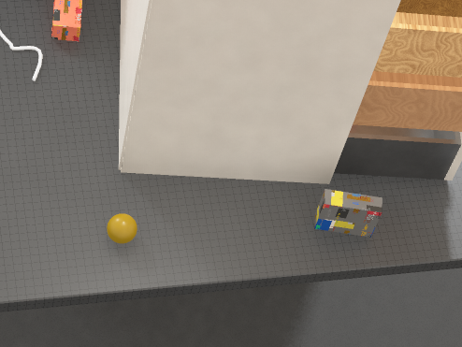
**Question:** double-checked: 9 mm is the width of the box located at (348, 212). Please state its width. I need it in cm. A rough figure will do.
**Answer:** I think there's been a mix-up: it looks like 9 cm, not 9 mm.

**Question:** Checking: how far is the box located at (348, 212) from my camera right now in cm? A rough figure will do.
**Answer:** about 226 cm

